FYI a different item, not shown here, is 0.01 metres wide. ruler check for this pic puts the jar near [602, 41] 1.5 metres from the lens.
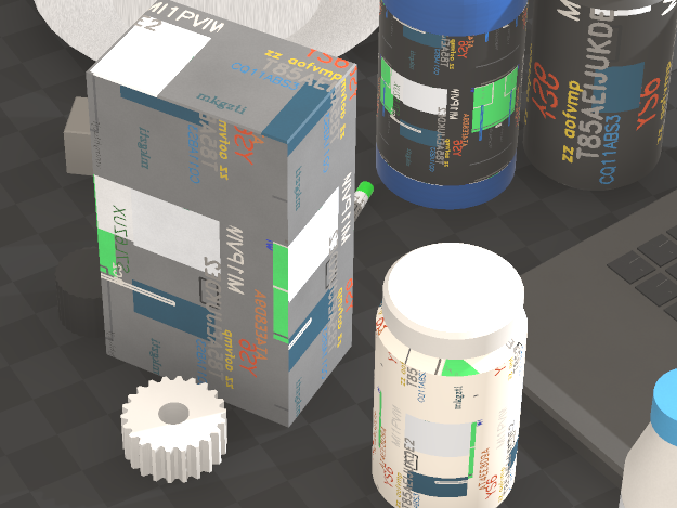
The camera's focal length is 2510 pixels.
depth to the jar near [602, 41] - 1.5 metres.
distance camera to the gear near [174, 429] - 1.4 metres.
